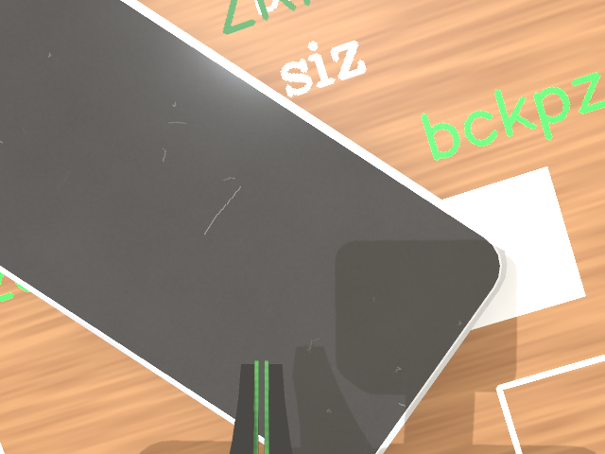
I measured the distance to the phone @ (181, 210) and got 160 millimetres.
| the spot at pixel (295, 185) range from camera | 159 millimetres |
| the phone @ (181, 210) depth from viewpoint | 160 millimetres |
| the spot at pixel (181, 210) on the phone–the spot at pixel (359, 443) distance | 64 millimetres |
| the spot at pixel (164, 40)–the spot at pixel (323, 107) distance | 37 millimetres |
